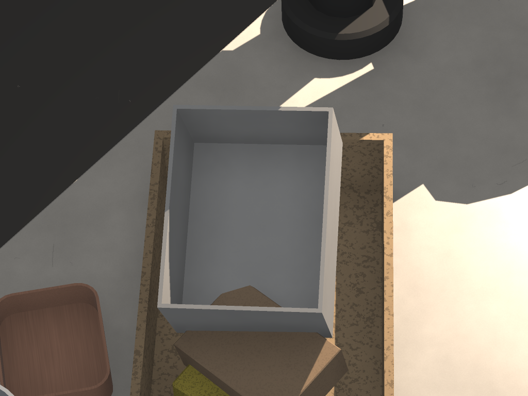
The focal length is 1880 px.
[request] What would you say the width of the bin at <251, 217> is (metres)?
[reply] 0.14
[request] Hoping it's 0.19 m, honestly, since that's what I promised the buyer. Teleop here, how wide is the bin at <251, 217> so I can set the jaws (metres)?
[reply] 0.14
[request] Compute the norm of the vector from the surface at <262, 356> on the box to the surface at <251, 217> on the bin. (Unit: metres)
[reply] 0.12
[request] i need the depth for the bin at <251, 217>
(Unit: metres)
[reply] 1.51
